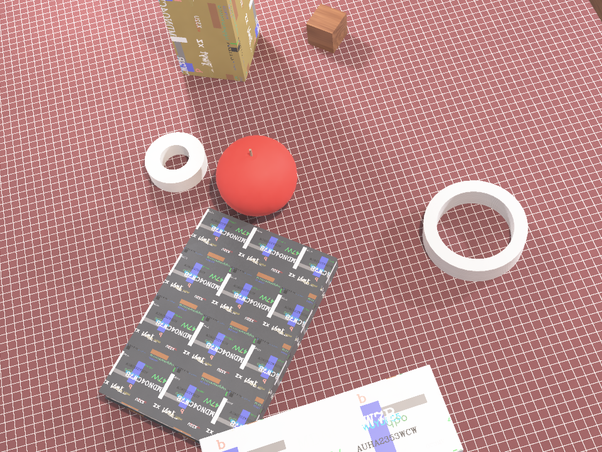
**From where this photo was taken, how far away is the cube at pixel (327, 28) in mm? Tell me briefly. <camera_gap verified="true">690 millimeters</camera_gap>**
The camera sees the cube at pixel (327, 28) at a depth of 690 millimeters.

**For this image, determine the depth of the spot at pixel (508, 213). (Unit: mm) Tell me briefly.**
The z-distance from the camera to the spot at pixel (508, 213) is 608 millimeters.

